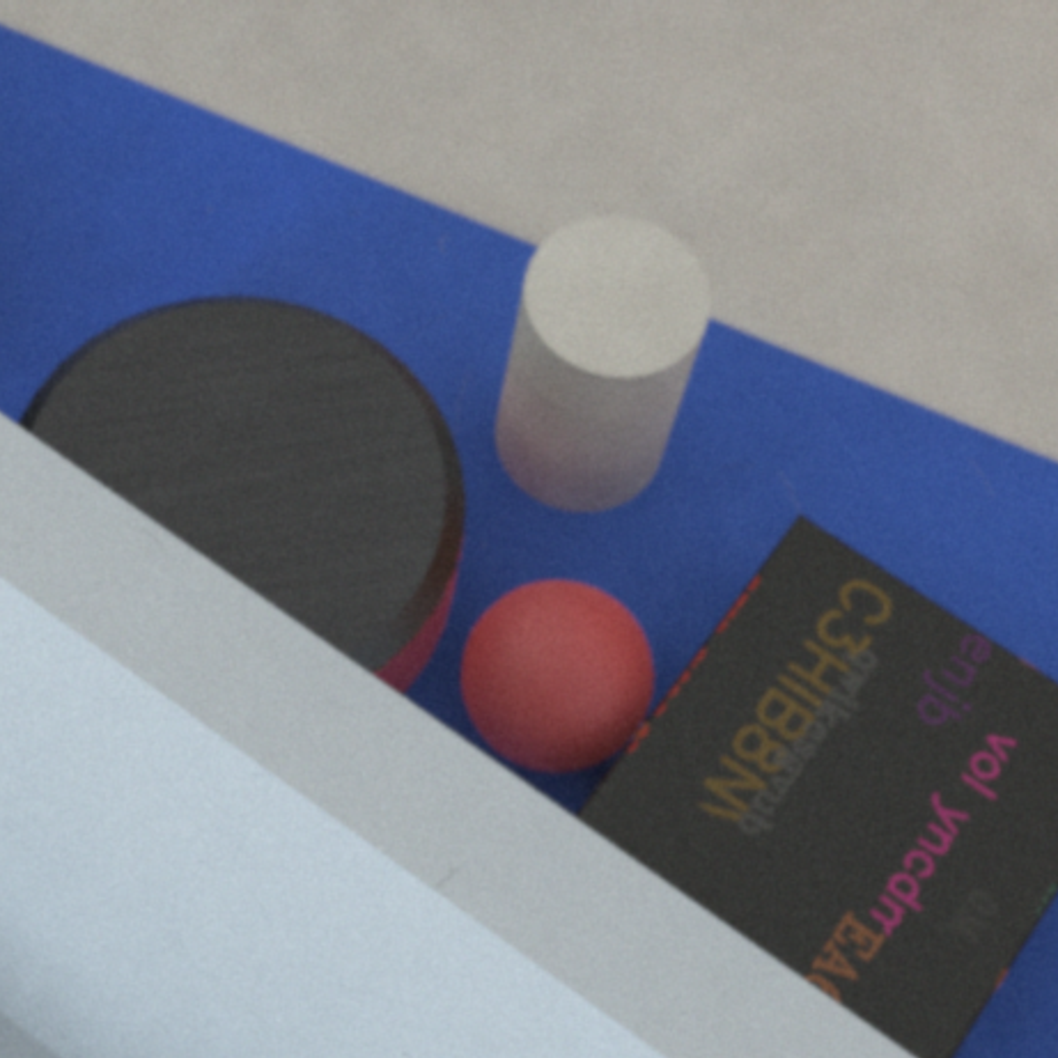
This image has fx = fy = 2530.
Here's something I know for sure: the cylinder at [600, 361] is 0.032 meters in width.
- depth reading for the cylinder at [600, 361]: 0.445 meters.
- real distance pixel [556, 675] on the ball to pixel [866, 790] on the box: 0.058 meters.
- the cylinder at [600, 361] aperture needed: 0.032 meters.
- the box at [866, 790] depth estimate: 0.441 meters.
